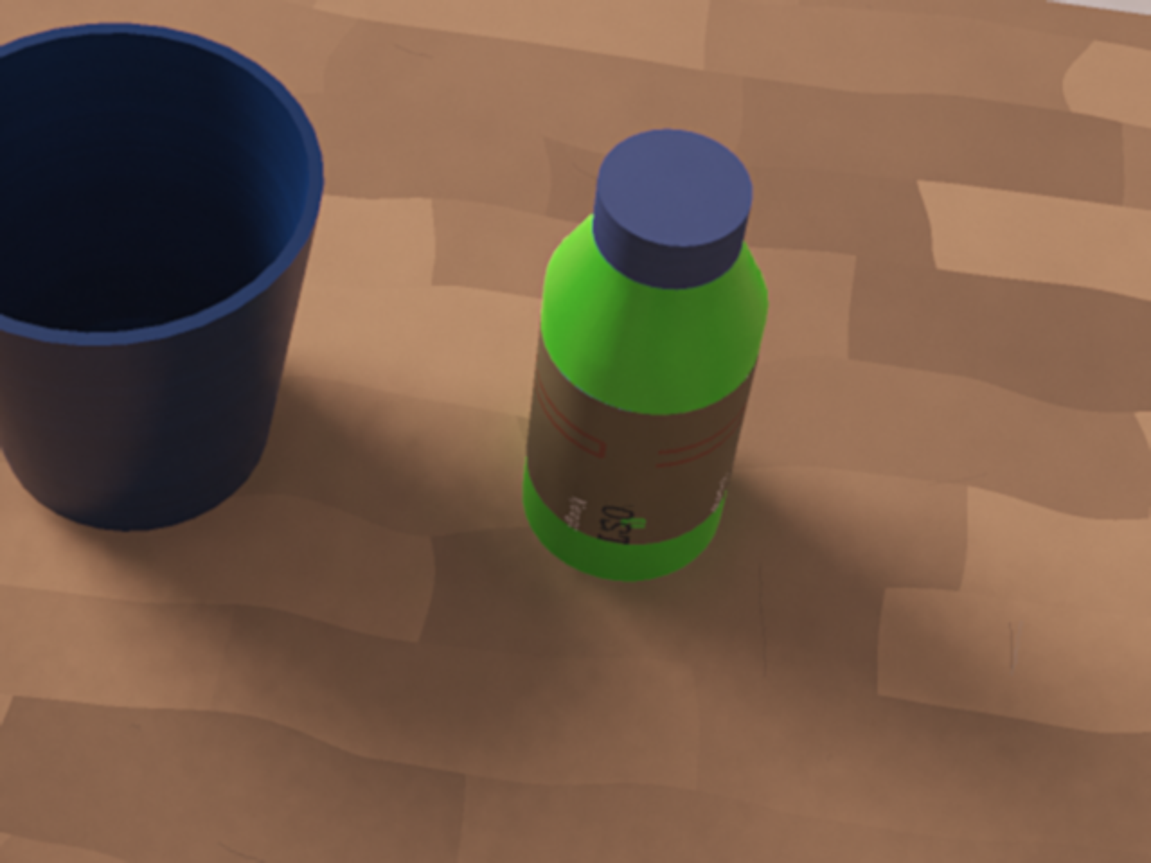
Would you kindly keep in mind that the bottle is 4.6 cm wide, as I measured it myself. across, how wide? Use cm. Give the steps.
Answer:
True span ≈ 4.6 cm (given)
Answer: 4.6 cm
